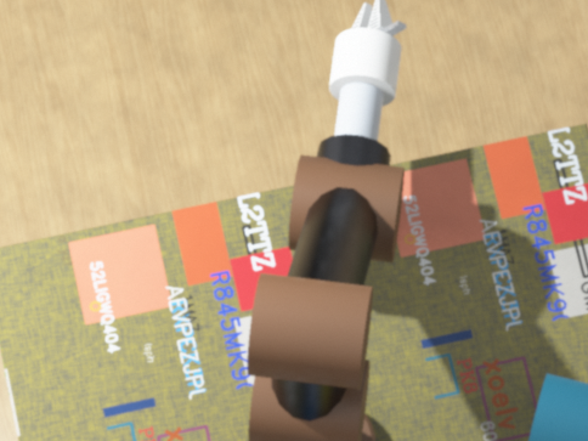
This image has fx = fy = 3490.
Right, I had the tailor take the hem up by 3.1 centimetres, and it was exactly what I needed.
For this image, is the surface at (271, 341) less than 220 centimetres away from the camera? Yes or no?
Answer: no
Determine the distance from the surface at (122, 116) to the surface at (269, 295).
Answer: about 134 centimetres
